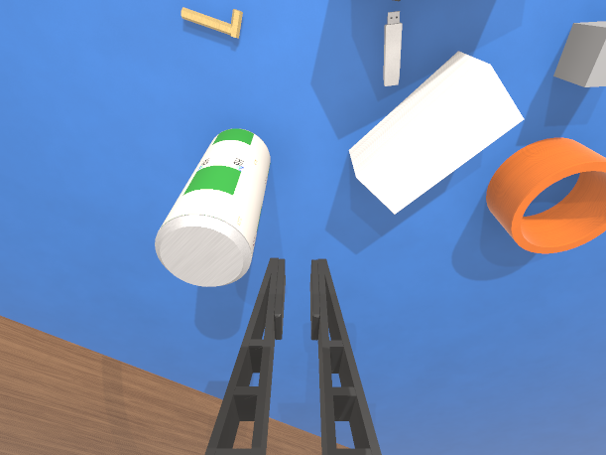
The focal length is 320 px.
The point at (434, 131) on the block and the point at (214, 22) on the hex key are 16.8 centimetres apart.
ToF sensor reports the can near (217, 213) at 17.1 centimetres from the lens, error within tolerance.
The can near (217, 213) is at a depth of 17.1 centimetres.
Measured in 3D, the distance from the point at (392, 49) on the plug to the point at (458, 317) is 34.2 centimetres.
